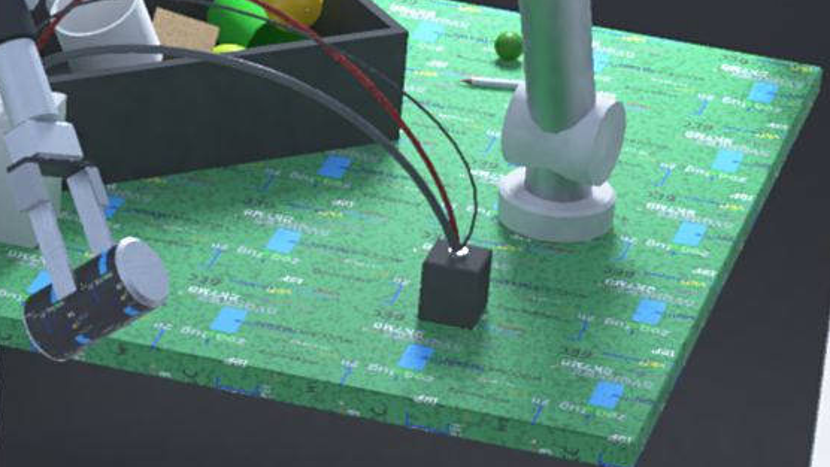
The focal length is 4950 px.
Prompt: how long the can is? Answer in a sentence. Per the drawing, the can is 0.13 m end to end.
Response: I'll go with the given 0.13 m.

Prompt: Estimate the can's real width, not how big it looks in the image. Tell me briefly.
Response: 0.06 m wide.

